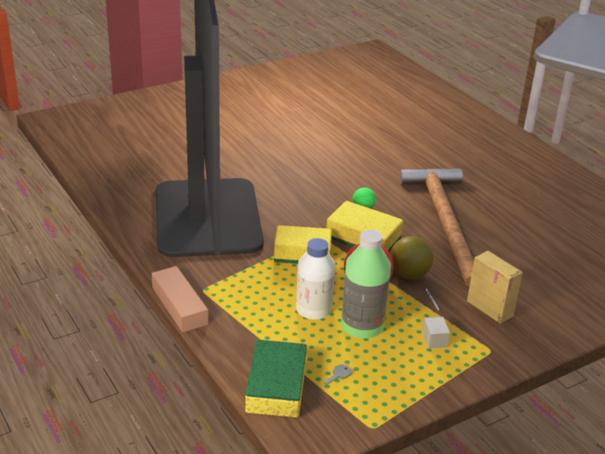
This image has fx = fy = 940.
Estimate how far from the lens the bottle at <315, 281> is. Close to 1.33 metres.
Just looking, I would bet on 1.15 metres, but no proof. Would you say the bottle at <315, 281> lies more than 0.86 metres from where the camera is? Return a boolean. True
